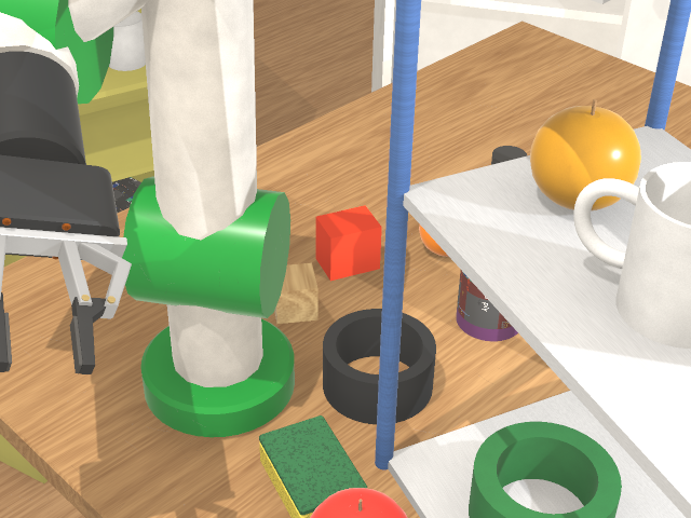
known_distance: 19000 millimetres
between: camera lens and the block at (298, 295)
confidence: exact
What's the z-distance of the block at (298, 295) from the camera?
Roughly 1020 millimetres. The 19000 millimetres figure must have the wrong number or unit.
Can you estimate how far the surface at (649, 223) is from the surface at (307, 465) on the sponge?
379 millimetres
